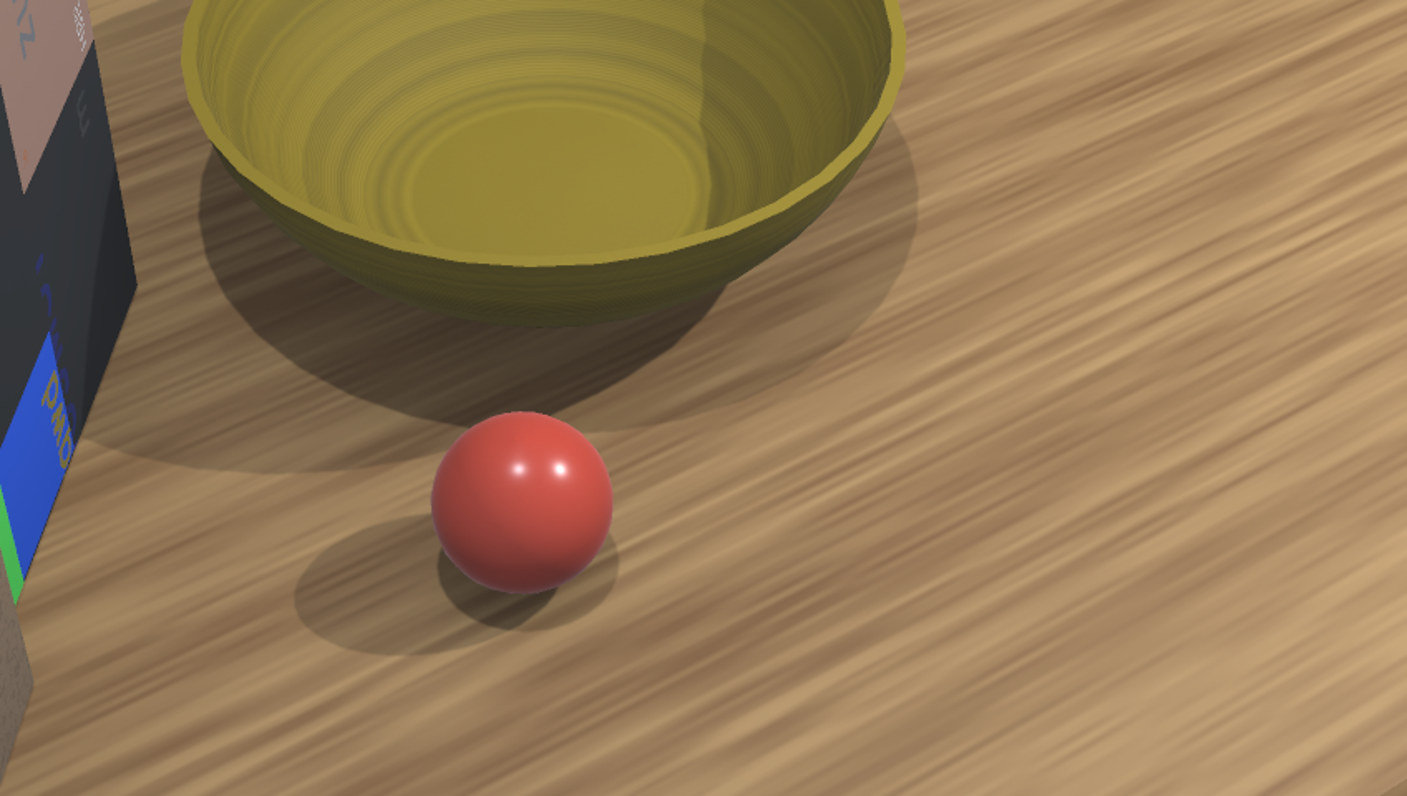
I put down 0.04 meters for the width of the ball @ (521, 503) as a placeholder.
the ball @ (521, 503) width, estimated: 0.03 meters
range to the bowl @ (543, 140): 0.58 meters
